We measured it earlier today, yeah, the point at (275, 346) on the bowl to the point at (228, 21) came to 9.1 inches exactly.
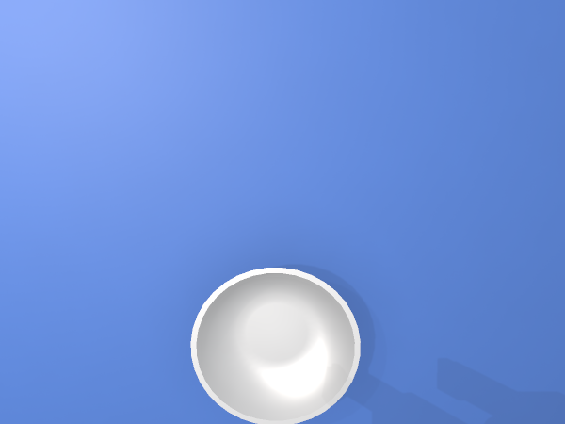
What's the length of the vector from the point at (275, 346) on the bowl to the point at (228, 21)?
9.1 inches
